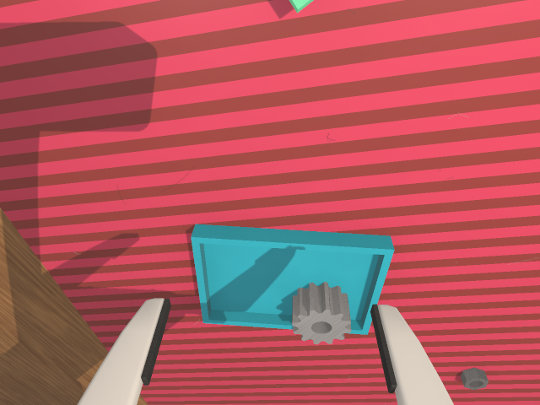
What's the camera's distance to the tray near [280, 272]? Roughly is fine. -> I'd say 9 inches.
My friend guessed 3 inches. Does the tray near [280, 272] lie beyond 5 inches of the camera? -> Yes.
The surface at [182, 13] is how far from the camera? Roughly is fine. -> I'd say 6 inches.
